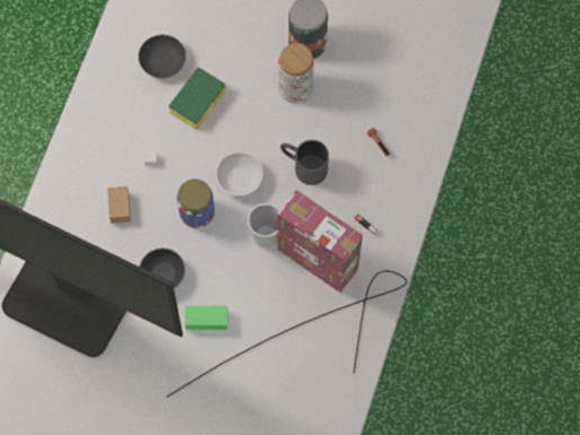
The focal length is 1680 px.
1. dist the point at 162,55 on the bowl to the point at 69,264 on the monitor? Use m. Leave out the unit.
0.61
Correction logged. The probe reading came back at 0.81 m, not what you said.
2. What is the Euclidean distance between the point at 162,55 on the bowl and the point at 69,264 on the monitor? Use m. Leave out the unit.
0.81
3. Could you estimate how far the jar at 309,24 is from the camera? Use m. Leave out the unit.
4.32
